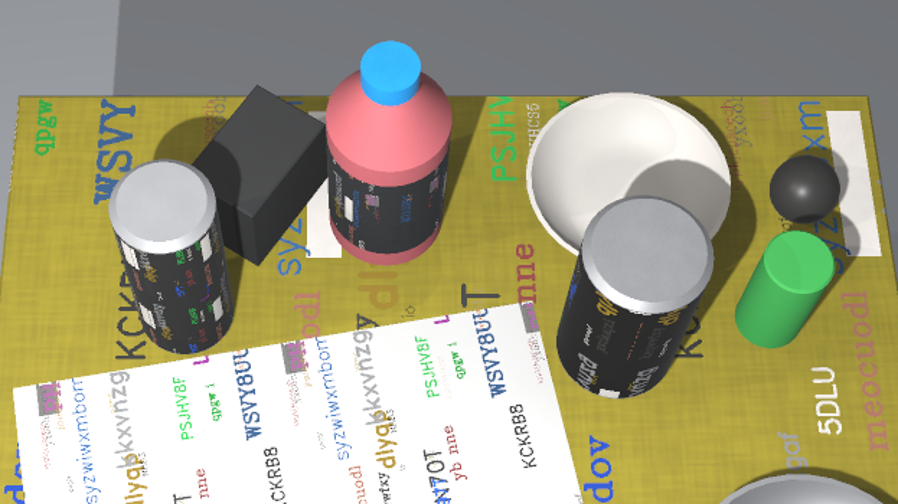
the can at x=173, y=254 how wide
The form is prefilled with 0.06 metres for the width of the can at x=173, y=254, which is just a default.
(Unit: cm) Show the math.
Depth ≈ 81.3 cm
Endpoints: (125, 271), (222, 242)
Apparent size = √((222 − 125)² + (271 − 242)²) = 101 px
Focal length ≈ 1600 px
Real size = depth × apparent size ÷ focal length = 81.3 × 101 ÷ 1600 = 5.1 cm
